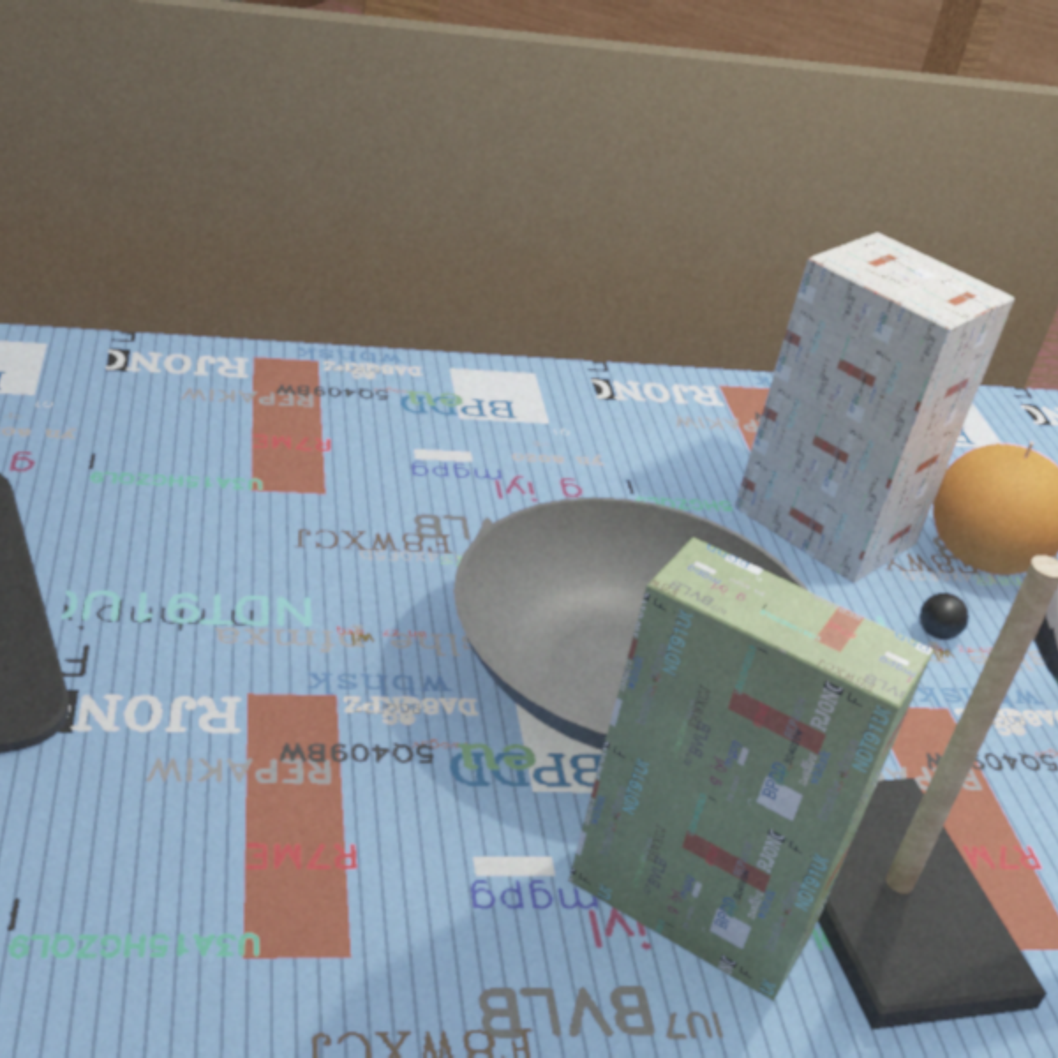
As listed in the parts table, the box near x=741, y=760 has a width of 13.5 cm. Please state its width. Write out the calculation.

Actual size ≈ 13.5 cm (from the question)
There's nothing to calculate: the width is 13.5 cm.
